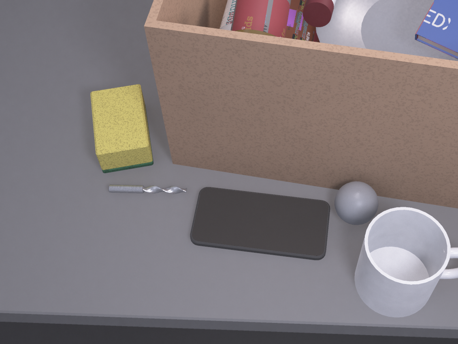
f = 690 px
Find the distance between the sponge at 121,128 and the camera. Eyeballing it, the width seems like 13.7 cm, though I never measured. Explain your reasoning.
Actual size ≈ 5.9 cm
Endpoints: (94, 132), (148, 124)
Size in pixels = √((148 - 94)² + (132 - 124)²) = 55 px
Depth = focal length × actual size / size in pixels = 690 × 5.9 / 55 = 74.0 cm
